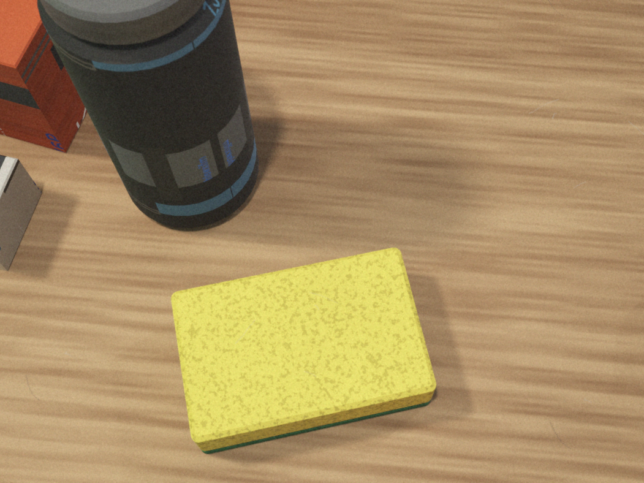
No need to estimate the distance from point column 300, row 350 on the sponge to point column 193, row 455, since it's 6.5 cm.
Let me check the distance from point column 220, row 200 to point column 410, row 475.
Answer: 14.4 cm
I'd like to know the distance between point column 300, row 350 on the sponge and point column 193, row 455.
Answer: 6.5 cm
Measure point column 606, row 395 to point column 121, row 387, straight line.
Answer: 21 cm
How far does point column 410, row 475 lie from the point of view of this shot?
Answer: 35.6 cm
